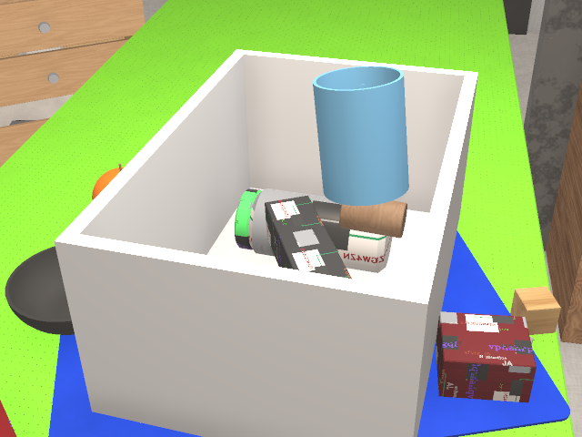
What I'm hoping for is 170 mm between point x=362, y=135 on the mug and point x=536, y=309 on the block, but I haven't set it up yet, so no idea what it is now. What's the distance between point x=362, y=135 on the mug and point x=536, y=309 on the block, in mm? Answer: Between point x=362, y=135 on the mug and point x=536, y=309 on the block, the distance is 220 mm.
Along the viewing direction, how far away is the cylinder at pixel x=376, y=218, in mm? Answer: The cylinder at pixel x=376, y=218 has a depth from the camera of 704 mm.
